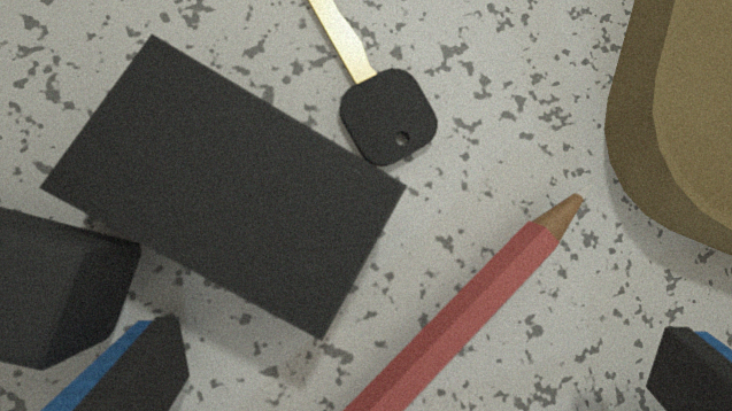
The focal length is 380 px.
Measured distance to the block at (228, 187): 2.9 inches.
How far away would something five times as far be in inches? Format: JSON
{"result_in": 14.5}

